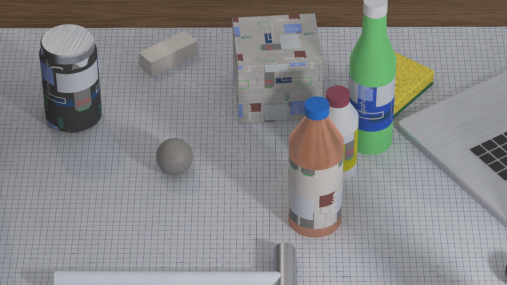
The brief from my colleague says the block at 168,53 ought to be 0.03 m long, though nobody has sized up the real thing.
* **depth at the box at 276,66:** 2.53 m
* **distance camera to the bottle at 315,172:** 2.35 m
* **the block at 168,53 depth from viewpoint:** 2.67 m
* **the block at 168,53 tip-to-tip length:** 0.09 m
